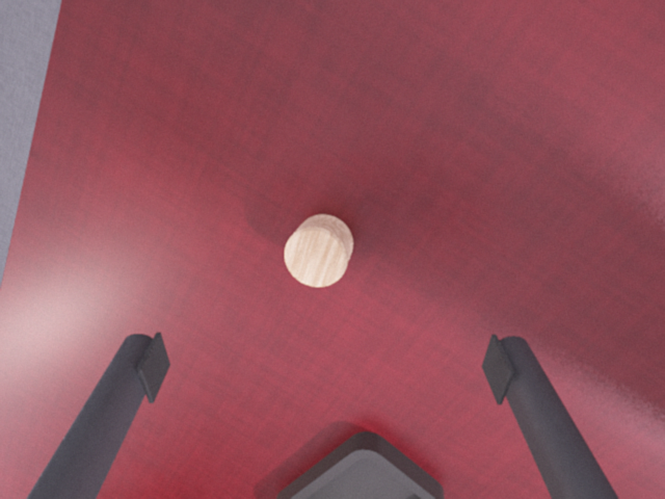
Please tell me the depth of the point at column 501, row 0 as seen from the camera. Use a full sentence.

The scene depth at the point at column 501, row 0 is 5.9 in.

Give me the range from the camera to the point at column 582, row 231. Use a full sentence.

The camera sees the point at column 582, row 231 at a depth of 6.8 in.

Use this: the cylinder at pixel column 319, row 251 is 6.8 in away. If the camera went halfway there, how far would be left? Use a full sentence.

That would be 3.4 in.

